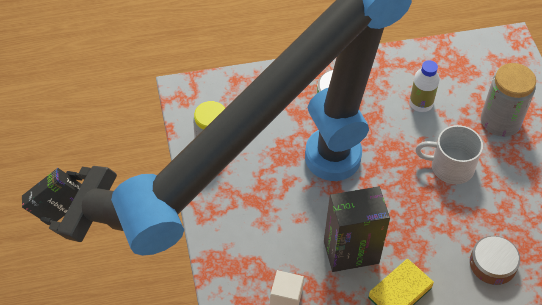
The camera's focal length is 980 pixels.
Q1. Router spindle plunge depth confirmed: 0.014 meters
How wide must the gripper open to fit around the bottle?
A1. 0.05 meters

